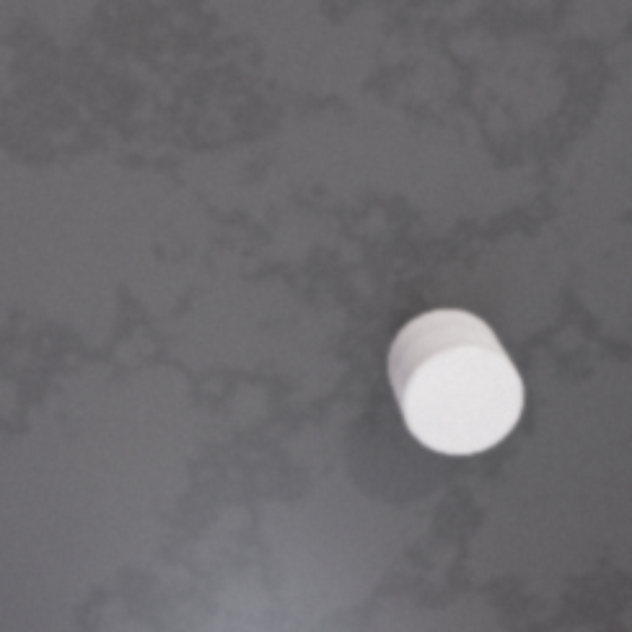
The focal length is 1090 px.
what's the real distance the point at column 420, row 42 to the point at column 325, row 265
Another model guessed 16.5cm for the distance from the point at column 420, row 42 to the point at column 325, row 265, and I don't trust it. 9cm
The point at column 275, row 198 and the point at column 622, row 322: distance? 14.5cm
